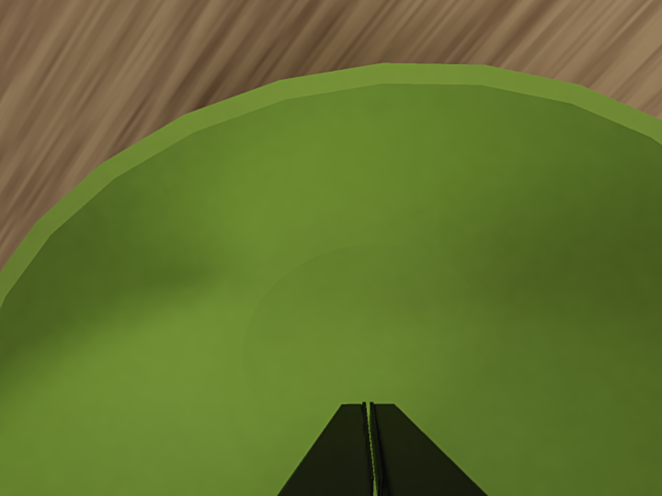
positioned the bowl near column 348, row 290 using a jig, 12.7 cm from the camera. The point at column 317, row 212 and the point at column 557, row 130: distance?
5 cm
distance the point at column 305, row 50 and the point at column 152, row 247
4.8 cm
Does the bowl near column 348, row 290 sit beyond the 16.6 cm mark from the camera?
no
